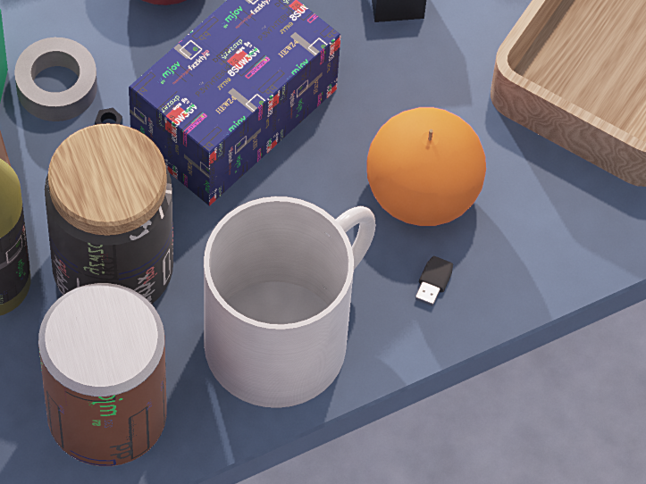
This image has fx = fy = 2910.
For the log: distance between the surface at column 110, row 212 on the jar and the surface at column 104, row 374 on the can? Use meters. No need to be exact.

Estimated: 0.1 meters.

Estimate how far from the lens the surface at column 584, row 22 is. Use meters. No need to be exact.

I'd say 1.9 meters.

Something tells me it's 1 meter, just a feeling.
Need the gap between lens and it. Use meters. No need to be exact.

Roughly 1.9 meters.

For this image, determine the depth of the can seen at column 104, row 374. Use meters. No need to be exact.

Maybe 1.7 meters.

